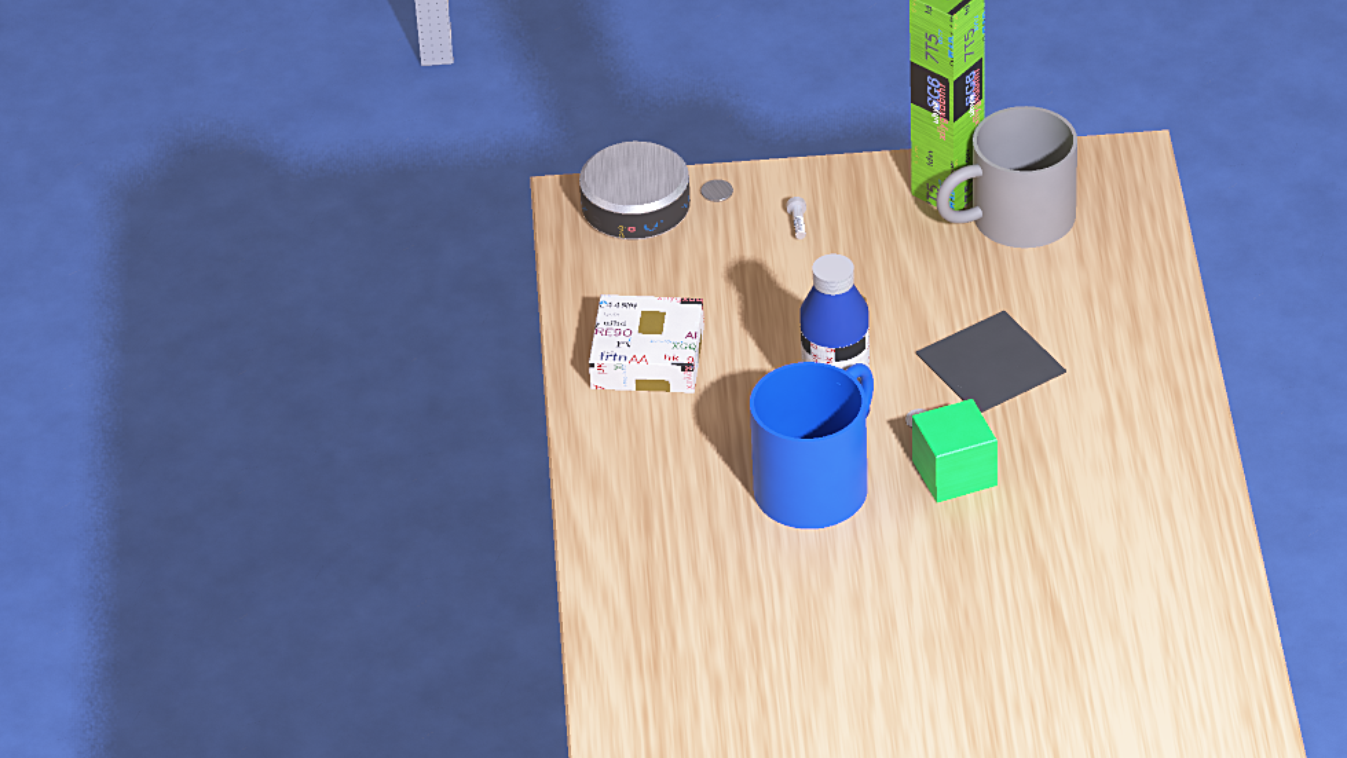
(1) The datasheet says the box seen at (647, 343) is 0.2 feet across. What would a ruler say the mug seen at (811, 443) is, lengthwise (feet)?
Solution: 0.3 feet
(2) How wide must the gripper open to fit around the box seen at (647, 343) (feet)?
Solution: 0.2 feet
